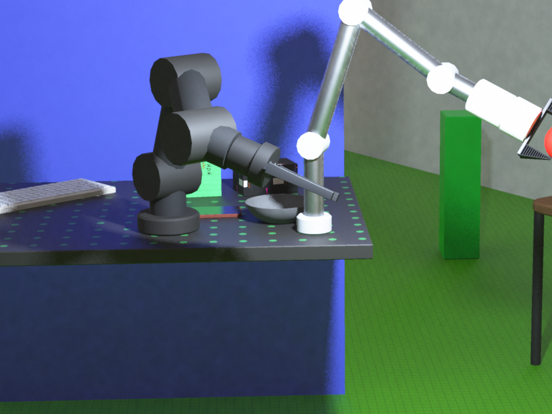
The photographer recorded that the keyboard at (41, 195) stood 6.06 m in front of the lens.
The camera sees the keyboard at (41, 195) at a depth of 6.06 m.
